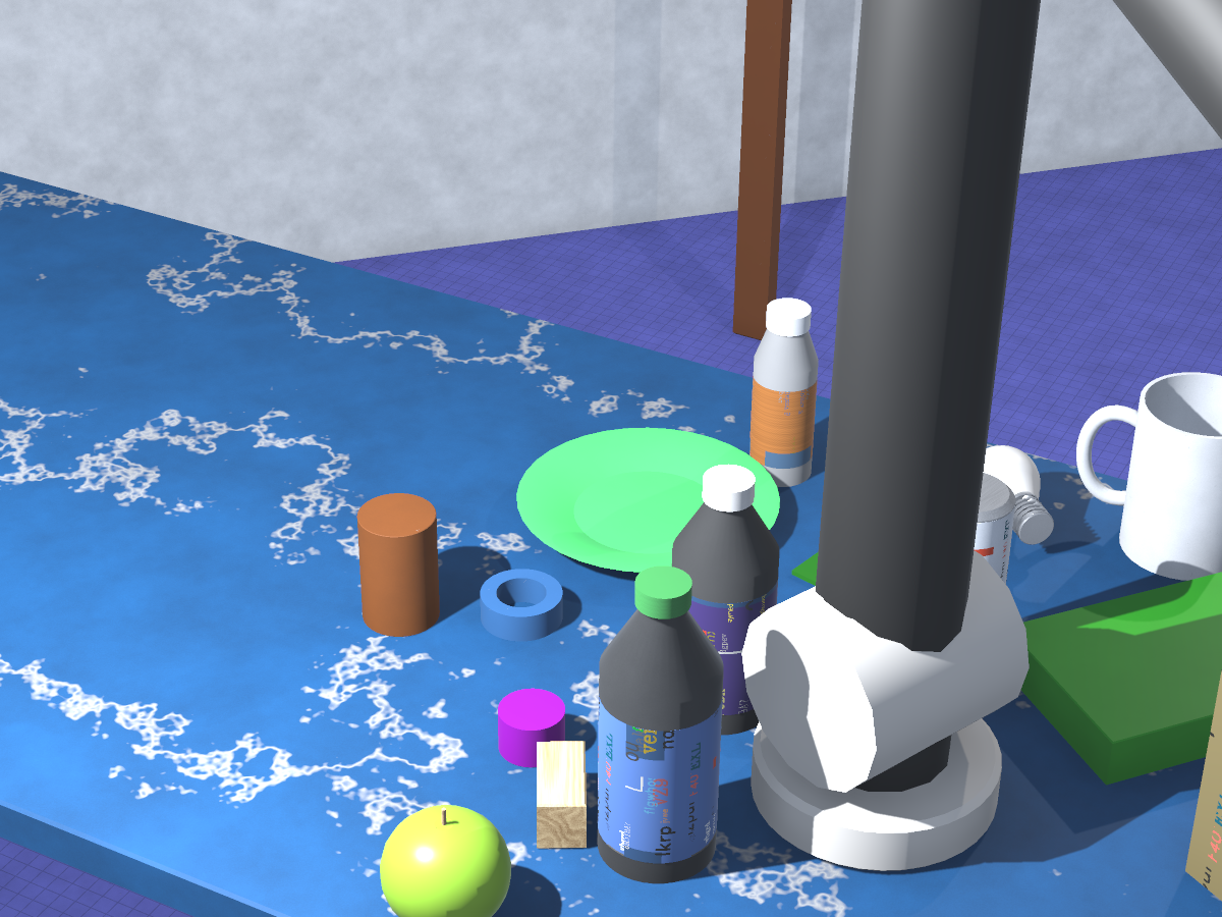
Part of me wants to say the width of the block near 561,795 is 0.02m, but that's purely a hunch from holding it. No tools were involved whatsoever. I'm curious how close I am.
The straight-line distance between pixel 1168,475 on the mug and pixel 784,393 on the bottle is 0.26m.
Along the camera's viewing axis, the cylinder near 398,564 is 1.51m out.
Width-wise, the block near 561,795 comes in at 0.03m.
